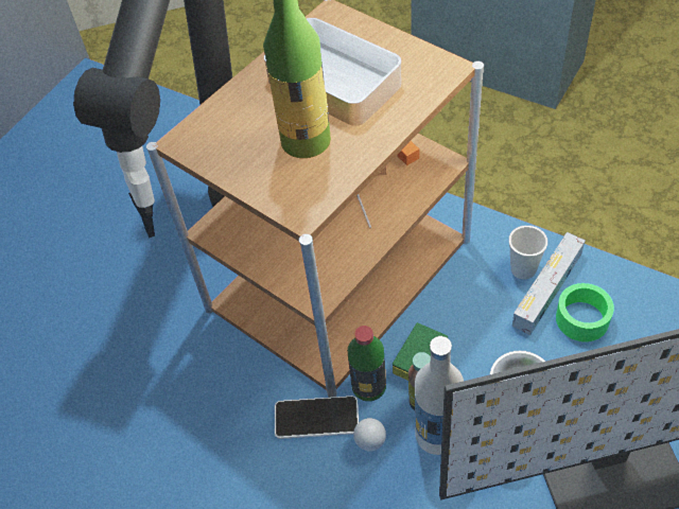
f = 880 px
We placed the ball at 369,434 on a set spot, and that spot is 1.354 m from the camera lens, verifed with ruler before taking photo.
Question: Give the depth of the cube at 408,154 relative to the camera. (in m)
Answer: 1.427

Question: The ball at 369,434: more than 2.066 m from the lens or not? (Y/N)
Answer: N

